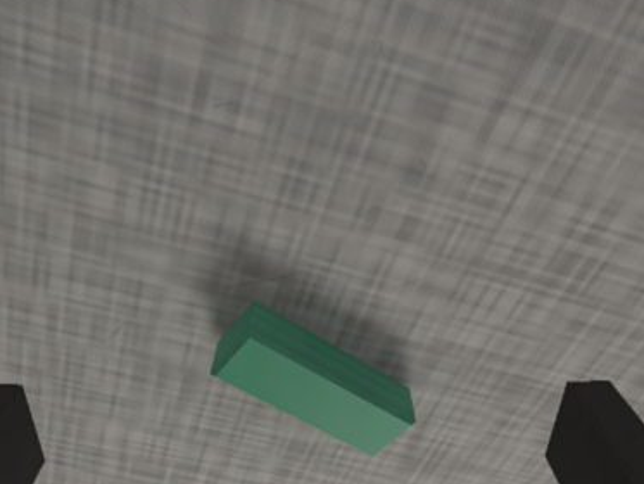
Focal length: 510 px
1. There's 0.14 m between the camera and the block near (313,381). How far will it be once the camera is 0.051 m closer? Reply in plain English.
That would be 0.089 m.
